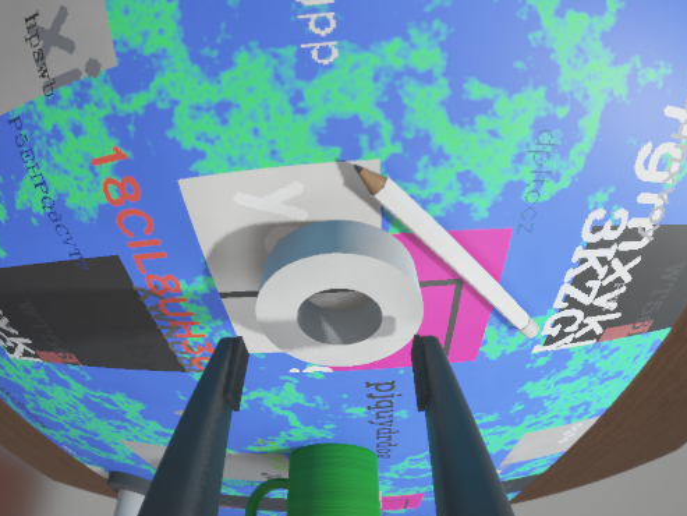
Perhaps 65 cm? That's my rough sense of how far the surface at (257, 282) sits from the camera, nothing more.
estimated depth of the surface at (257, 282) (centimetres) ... 15
